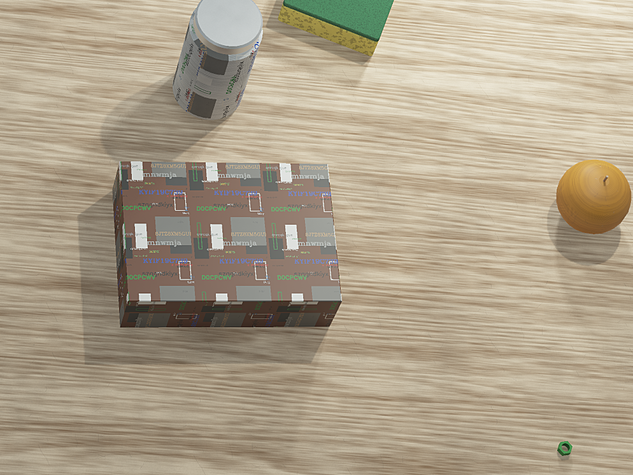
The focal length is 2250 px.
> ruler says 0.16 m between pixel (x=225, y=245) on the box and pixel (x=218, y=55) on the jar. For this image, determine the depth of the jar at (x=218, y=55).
The camera is 1.88 m from the jar at (x=218, y=55).
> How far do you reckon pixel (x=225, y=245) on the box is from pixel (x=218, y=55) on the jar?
I get 0.16 m.
